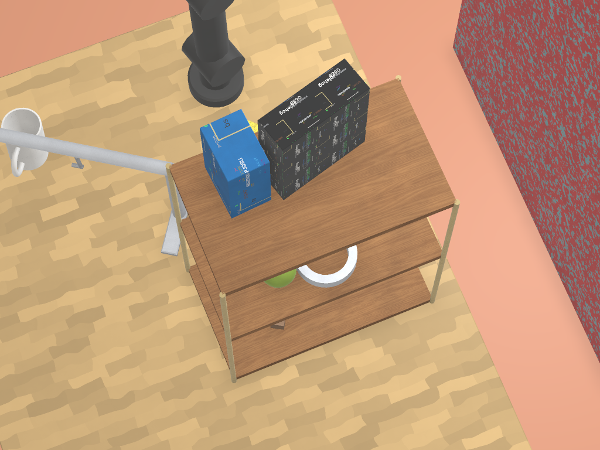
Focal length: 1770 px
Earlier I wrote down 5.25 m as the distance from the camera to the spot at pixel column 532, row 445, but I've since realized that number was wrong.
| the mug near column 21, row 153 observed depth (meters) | 3.1 |
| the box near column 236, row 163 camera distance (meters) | 2.54 |
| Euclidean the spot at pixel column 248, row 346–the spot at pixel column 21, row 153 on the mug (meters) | 0.52 |
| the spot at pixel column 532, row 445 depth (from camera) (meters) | 3.79 |
